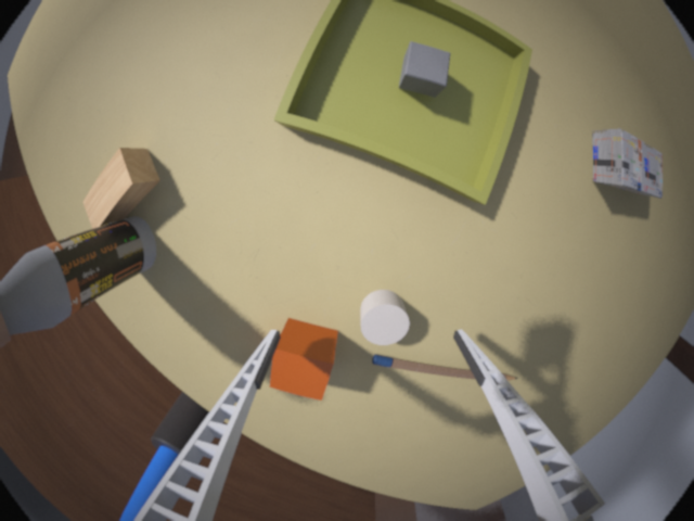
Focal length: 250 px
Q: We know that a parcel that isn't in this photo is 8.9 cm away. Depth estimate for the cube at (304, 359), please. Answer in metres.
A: 0.142m
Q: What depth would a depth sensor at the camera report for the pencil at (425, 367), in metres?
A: 0.178m
